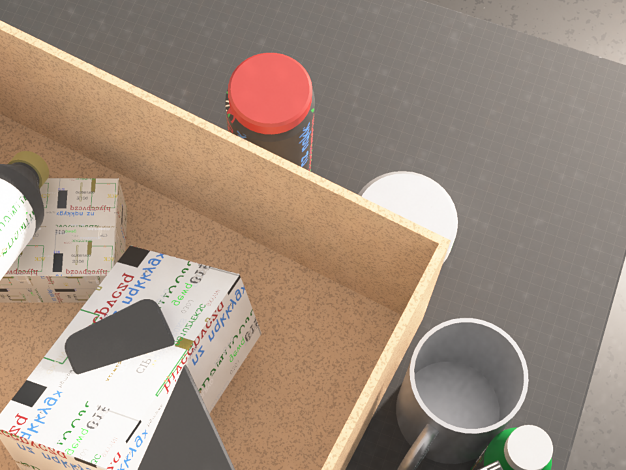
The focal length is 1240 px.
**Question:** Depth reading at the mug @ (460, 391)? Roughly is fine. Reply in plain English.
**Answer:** Looks like 96 centimeters.

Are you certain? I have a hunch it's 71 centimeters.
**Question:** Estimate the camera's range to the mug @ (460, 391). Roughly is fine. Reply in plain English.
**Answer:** 96 centimeters from the camera.

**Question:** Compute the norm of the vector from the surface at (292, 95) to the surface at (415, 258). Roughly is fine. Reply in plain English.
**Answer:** Around 15 centimeters.

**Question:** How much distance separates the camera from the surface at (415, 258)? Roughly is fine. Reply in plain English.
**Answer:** Its depth is about 87 centimeters.

